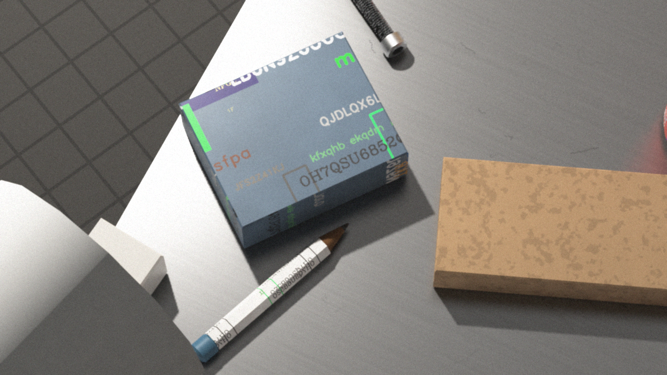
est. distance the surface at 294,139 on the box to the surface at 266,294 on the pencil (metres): 0.074
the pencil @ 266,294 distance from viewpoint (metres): 0.974
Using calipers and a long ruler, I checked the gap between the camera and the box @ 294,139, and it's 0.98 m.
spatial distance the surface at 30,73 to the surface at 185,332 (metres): 0.156
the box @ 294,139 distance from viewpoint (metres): 0.98
